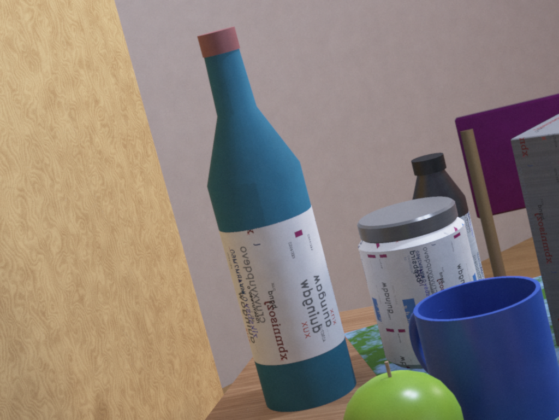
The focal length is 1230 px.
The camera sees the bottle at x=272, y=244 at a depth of 94.5 cm.
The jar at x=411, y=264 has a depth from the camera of 96.8 cm.
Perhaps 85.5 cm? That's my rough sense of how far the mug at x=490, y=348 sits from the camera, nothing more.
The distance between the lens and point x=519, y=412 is 81.4 cm.
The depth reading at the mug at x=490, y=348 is 80.6 cm.
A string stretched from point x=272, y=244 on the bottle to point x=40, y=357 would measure 19.7 cm.
